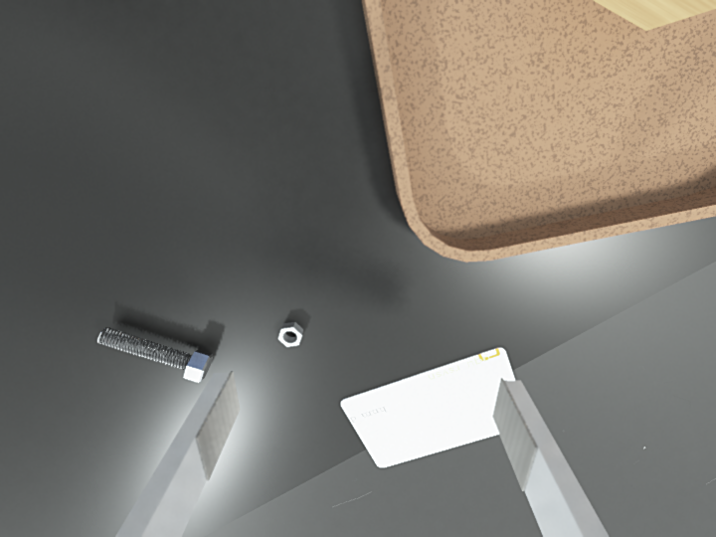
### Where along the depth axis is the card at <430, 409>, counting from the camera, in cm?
18

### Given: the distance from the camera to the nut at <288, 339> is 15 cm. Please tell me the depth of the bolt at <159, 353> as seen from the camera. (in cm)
14.7

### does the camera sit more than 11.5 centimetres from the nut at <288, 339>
Yes.

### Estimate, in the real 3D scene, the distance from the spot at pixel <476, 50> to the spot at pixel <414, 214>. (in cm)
5.3

